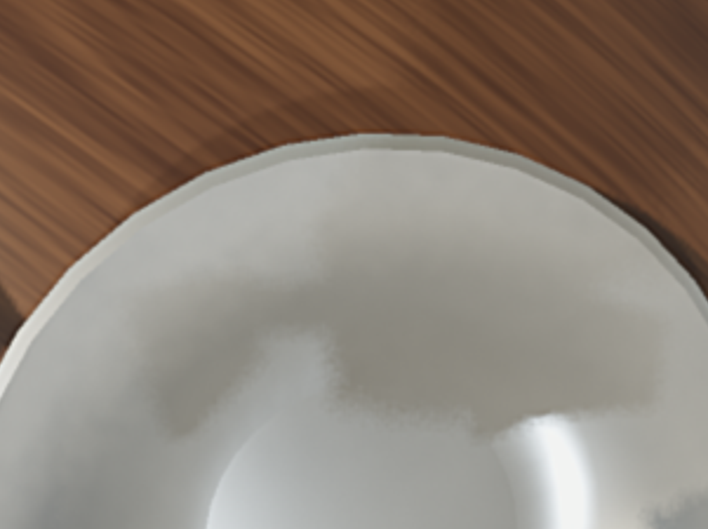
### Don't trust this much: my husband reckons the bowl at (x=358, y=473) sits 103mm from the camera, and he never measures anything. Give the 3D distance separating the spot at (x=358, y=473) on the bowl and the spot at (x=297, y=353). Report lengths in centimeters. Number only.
3.2

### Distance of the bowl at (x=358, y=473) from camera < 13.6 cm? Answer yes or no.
no

